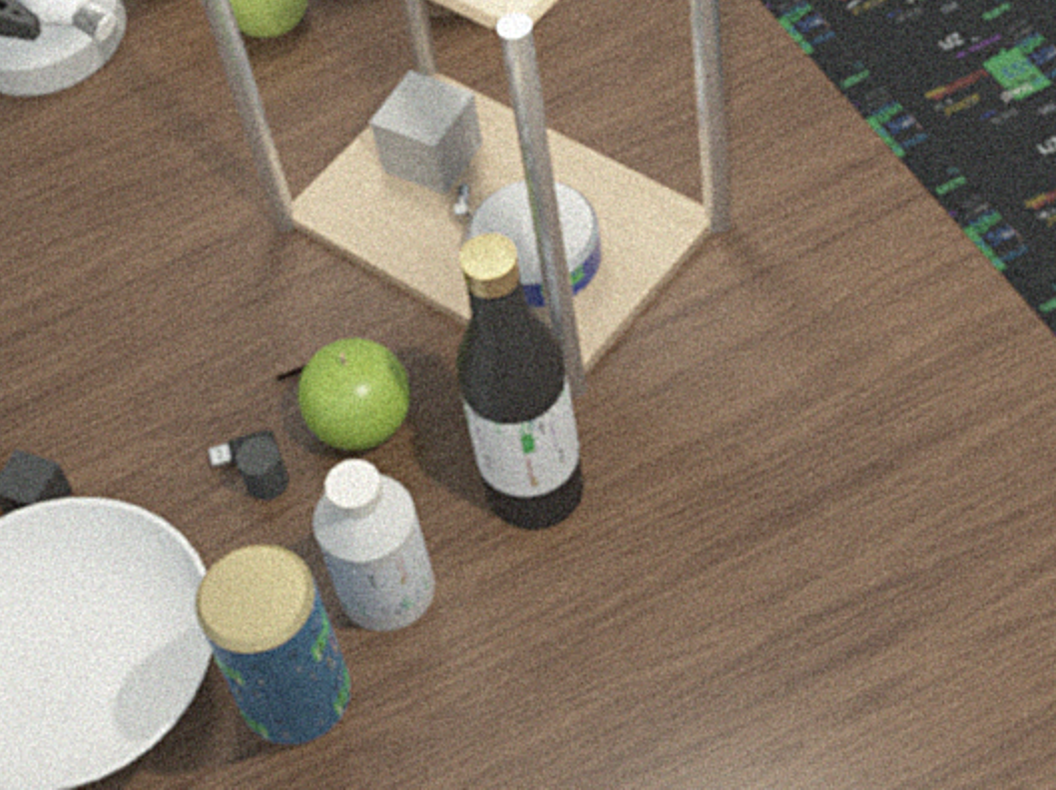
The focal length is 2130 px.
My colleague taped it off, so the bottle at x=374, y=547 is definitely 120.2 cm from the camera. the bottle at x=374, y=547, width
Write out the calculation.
Depth ≈ 120.2 cm (your figure)
Edge pixels: (325, 561), (417, 528)
Apparent size = √((417 − 325)² + (561 − 528)²) = 98 px
Physical size = depth × apparent size / focal length = 120.2 × 98 / 2130 = 5.5 cm
